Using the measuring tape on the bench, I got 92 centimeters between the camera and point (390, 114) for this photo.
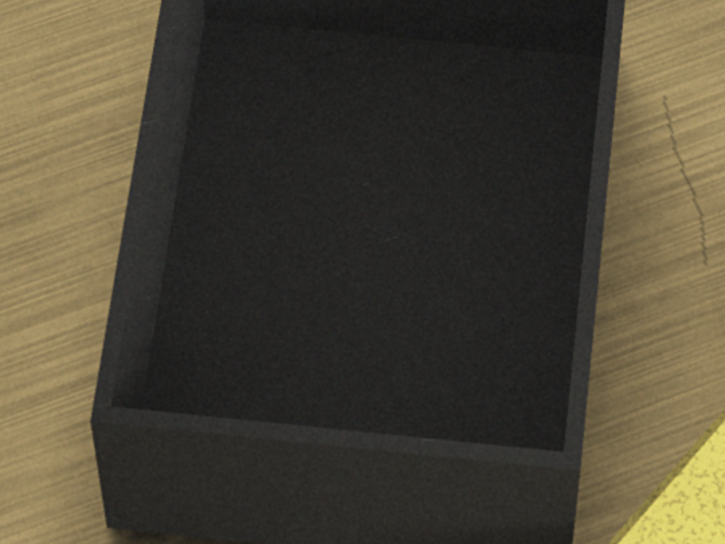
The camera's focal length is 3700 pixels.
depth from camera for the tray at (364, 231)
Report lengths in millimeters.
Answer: 904
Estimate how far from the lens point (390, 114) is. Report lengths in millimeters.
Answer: 920
